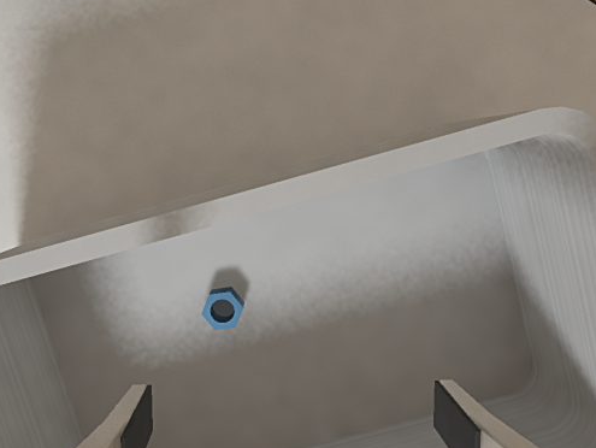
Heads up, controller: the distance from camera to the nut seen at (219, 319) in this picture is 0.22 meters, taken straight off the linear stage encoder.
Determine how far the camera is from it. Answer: 0.22 meters.
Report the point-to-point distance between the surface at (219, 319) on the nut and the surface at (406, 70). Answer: Approx. 0.14 meters.
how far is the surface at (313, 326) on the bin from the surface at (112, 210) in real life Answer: Approx. 0.1 meters.
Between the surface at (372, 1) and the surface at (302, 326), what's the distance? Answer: Approx. 0.14 meters.
